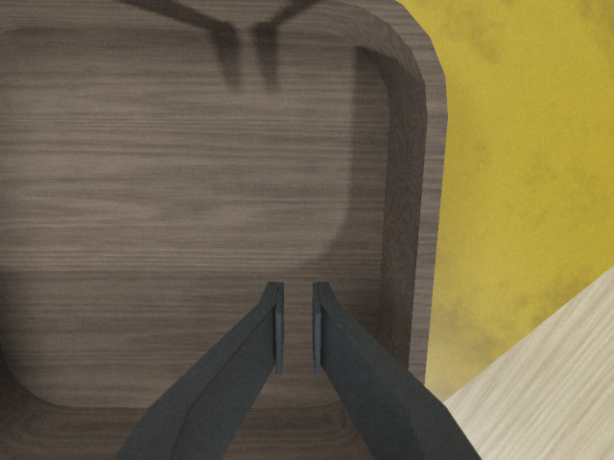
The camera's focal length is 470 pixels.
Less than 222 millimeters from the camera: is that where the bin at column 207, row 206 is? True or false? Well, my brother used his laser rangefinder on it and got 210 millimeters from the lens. true
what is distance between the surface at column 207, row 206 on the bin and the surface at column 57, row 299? I get 85 millimeters.
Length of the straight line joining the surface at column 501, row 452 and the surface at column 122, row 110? 254 millimeters
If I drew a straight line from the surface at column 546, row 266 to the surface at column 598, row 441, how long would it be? Straight line: 107 millimeters.
